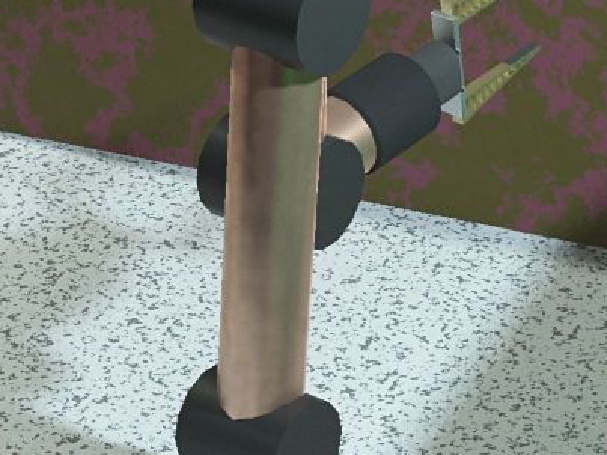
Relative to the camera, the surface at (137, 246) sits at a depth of 2.43 m.
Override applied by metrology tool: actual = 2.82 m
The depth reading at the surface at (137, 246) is 2.82 m.
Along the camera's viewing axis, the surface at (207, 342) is 2.64 m out.
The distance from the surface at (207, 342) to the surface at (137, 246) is 0.22 m.
